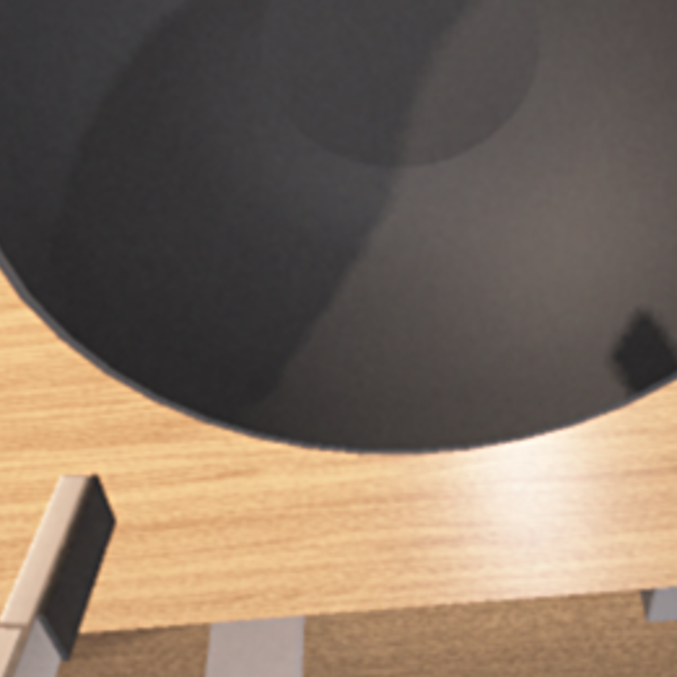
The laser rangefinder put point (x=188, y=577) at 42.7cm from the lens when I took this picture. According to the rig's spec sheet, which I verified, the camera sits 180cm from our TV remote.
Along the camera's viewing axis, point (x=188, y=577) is 42.7cm out.
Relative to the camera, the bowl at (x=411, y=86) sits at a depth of 19.7cm.
